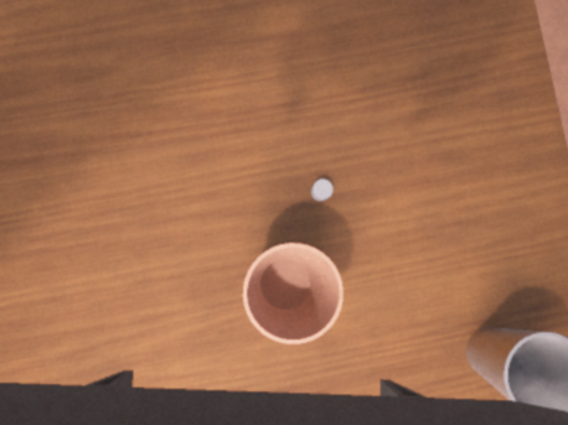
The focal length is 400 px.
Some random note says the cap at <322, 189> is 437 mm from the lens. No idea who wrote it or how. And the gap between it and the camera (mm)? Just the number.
430
